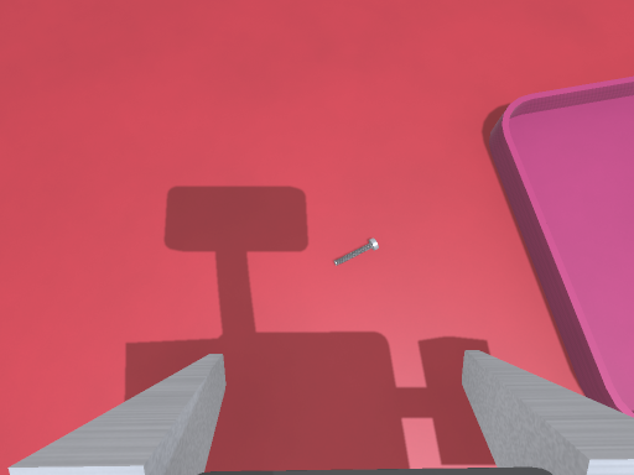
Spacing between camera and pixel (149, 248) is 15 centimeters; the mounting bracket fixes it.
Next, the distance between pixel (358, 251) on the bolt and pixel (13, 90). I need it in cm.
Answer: I get 17.8 centimeters.
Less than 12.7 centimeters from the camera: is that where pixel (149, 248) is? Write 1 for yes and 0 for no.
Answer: 0
